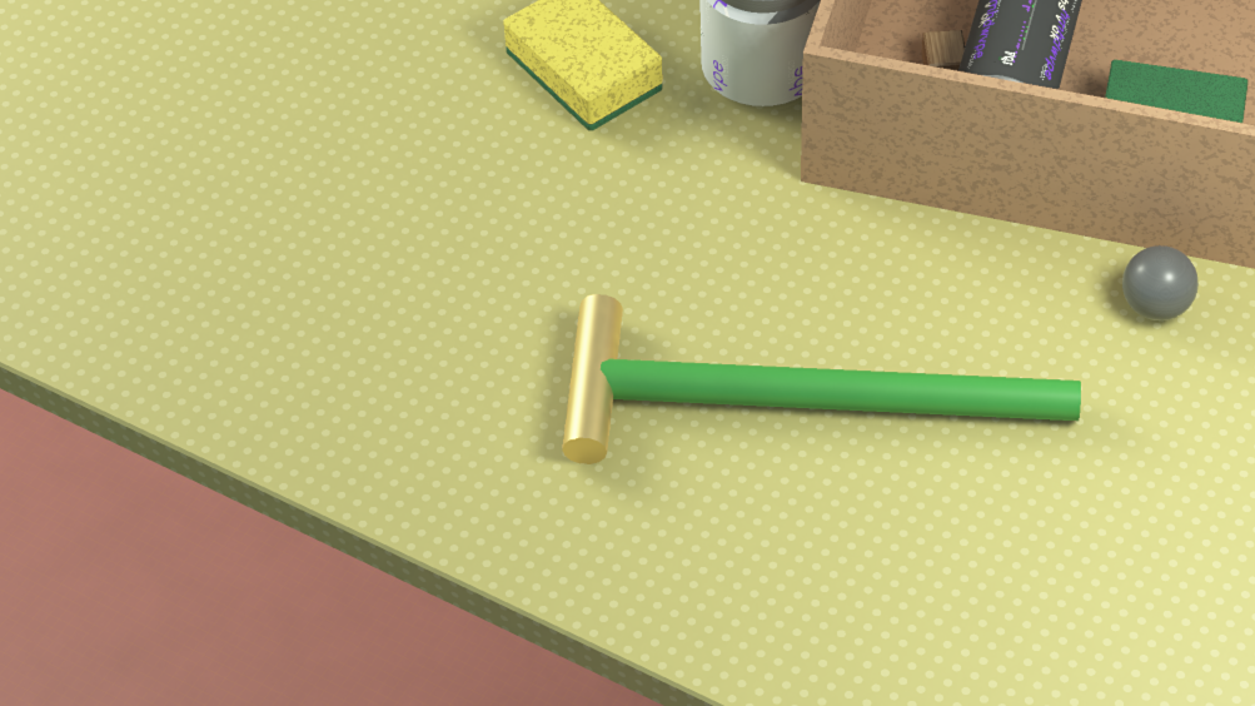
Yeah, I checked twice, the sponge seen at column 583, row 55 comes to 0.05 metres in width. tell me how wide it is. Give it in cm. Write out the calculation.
True size ≈ 5.0 cm (your figure)
There's nothing to calculate: the width is 5.0 cm.
